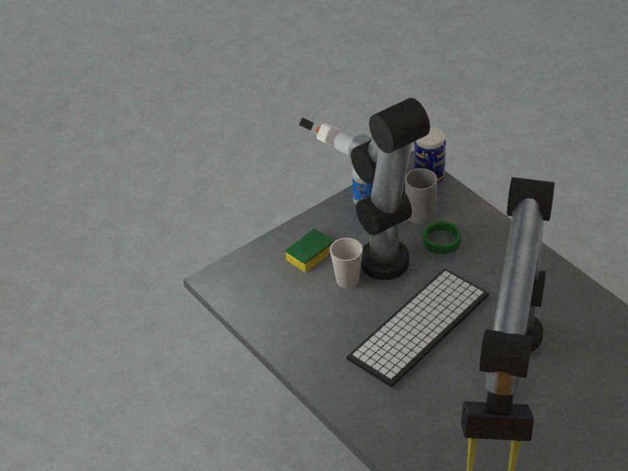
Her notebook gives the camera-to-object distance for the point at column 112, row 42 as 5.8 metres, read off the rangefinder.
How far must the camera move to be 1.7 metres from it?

That would be 4.1 metres.

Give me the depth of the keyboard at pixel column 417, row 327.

That's 3.3 metres.

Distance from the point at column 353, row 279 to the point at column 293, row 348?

0.3 metres

